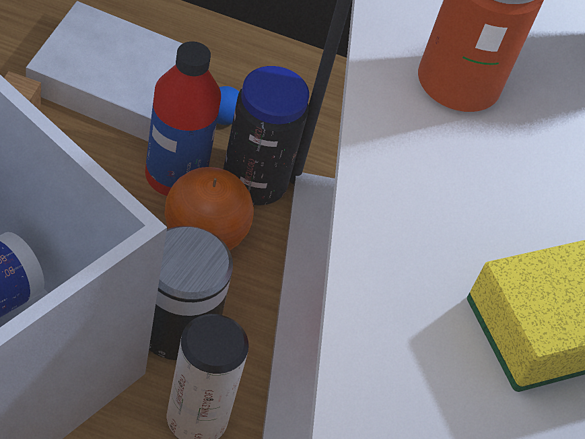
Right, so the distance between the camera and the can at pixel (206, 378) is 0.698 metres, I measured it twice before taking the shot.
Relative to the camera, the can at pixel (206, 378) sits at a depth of 0.698 metres.
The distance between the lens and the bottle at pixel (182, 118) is 0.817 metres.
